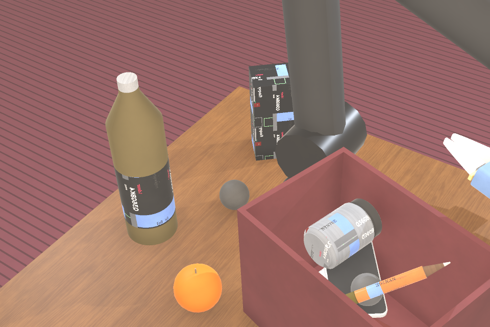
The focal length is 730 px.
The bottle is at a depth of 1.115 meters.
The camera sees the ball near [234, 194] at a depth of 1.254 meters.
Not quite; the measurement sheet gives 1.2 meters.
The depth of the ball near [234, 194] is 1.2 meters.
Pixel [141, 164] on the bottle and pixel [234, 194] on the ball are 0.196 meters apart.
